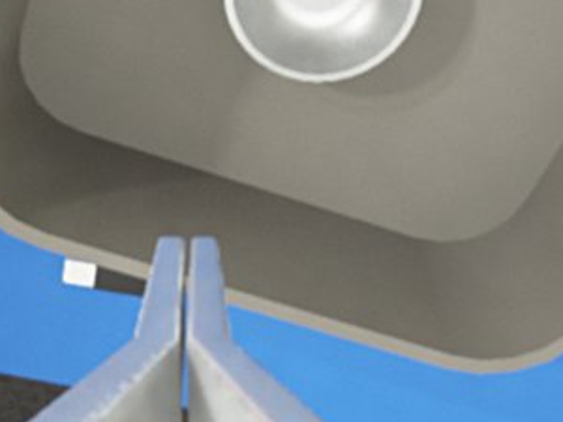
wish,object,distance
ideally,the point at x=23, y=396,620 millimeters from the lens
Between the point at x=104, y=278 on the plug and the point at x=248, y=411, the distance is 334 millimeters.
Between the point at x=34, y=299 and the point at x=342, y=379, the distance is 180 millimeters.
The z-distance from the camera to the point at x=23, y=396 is 746 millimeters.
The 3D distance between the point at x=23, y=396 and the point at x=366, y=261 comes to 464 millimeters.
